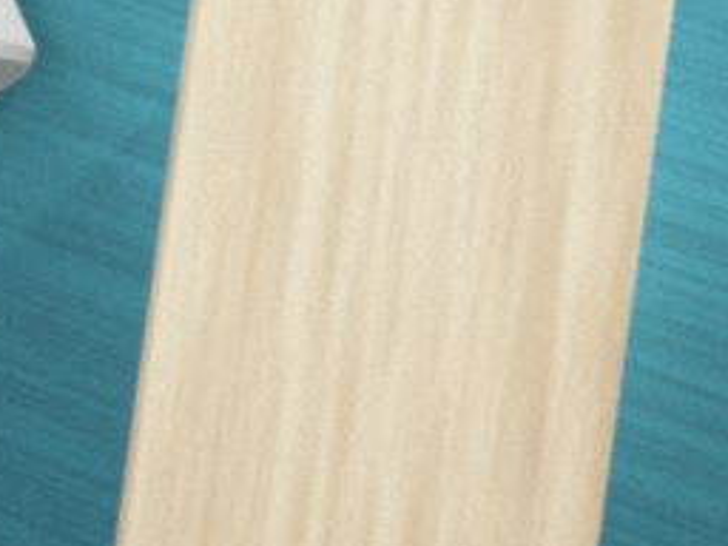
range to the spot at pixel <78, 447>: 16.9 cm
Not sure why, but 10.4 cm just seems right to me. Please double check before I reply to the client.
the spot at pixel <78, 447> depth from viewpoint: 16.9 cm
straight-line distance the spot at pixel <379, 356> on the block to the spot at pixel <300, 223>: 1.4 cm
